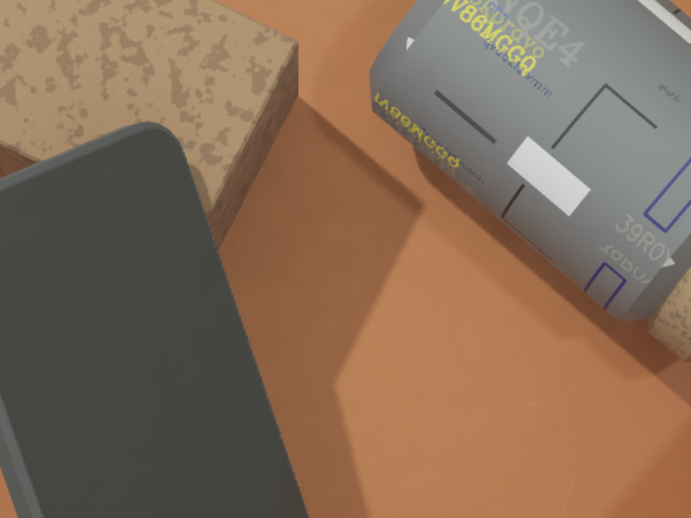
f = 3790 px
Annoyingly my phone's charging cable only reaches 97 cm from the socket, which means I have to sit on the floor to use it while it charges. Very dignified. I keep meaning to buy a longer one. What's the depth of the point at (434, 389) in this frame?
Approximately 93.8 cm

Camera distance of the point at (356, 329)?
Approximately 94 cm

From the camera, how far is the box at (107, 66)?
Approximately 88.3 cm

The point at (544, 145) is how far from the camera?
Approximately 88.6 cm

